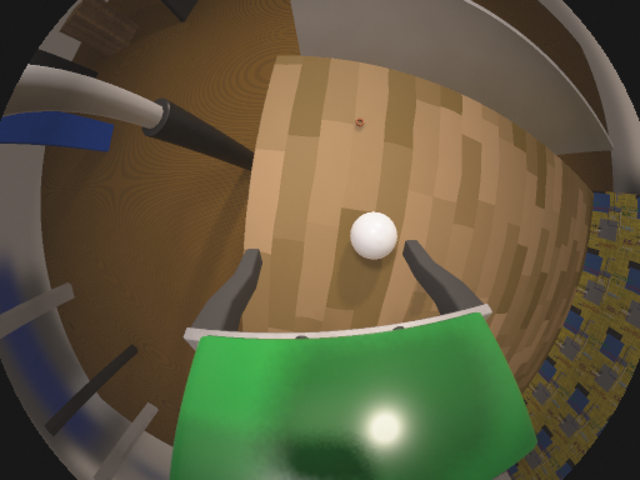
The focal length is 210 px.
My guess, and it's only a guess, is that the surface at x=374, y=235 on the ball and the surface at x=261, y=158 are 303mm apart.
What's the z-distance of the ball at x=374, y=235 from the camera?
Depth: 282mm.

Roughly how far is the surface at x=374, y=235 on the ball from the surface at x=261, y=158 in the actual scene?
About 224mm.

